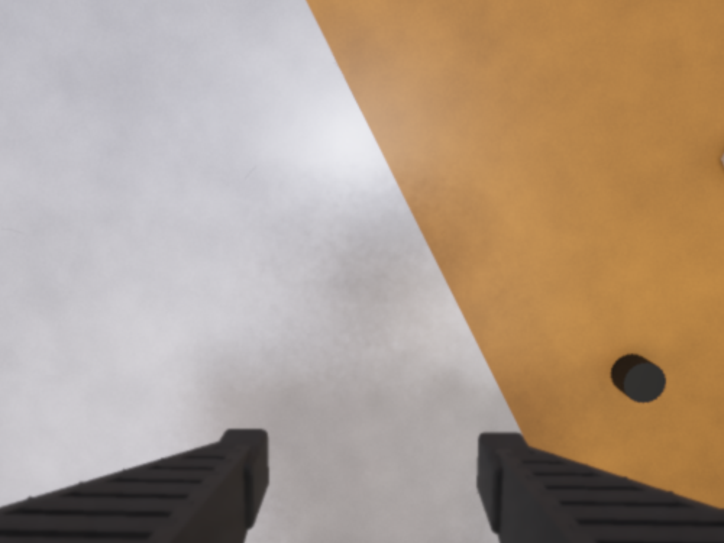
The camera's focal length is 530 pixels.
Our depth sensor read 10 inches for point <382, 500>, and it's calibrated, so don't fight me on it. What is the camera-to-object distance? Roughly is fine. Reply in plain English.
Relative to the camera, point <382, 500> sits at a depth of 10 inches.

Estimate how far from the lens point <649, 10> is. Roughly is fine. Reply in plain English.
Seen from the camera, point <649, 10> lies at a depth of 9 inches.

